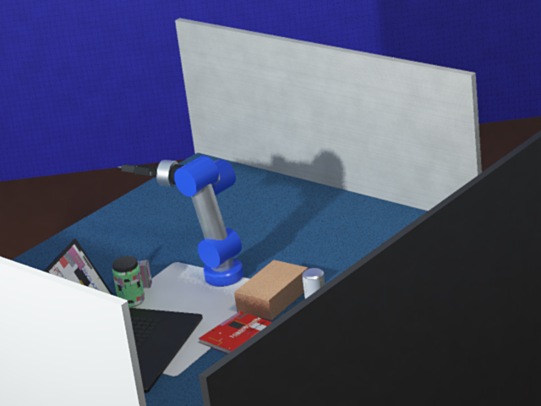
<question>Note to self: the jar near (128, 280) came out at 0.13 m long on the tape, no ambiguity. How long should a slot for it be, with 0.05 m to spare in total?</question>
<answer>That comes to 0.18 m.</answer>
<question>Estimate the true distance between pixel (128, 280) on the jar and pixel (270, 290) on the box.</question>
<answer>Straight line: 0.37 m.</answer>
